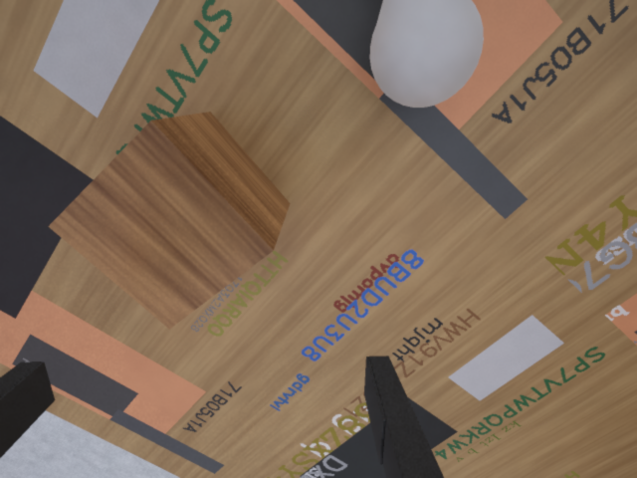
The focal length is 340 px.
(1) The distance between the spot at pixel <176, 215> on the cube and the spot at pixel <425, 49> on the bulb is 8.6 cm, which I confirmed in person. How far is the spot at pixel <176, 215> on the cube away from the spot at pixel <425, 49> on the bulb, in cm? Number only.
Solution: 8.6
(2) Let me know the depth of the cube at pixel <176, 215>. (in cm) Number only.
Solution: 10
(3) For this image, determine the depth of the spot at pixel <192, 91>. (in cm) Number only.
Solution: 13.2
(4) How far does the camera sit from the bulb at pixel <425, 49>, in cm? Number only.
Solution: 9.4
